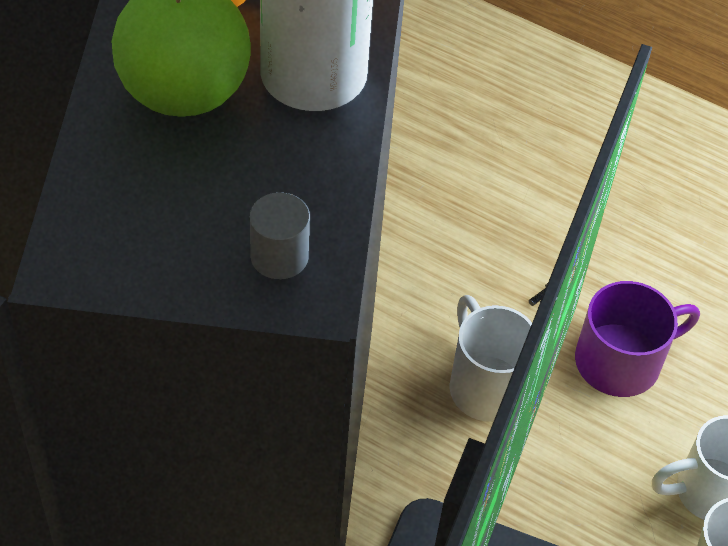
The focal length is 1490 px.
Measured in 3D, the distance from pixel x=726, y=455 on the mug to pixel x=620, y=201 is 32.2 cm.
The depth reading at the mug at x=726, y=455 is 140.4 cm.
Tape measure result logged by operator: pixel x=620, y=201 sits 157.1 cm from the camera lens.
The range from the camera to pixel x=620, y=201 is 157.1 cm.
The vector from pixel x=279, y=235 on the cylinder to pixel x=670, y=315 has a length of 70.6 cm.
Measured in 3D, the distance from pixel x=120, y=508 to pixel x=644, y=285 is 62.4 cm.
